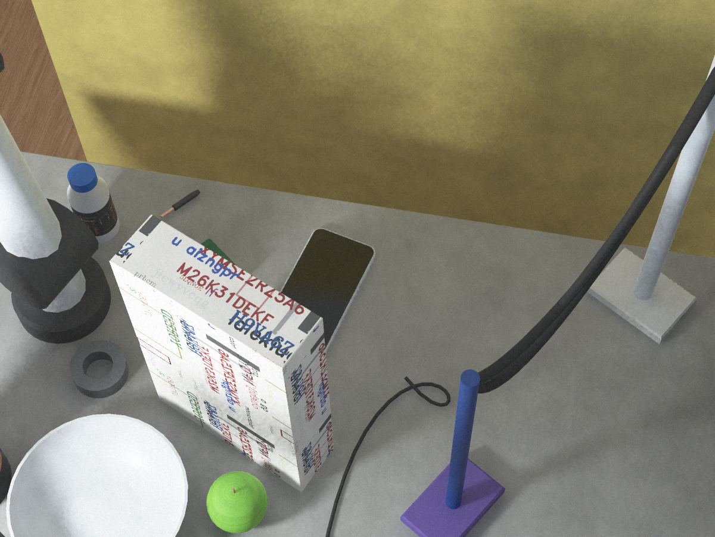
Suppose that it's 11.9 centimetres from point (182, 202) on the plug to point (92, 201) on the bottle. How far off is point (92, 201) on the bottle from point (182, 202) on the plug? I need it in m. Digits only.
0.119
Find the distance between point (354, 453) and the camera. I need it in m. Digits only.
1.311
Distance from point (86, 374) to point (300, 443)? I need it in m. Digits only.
0.291
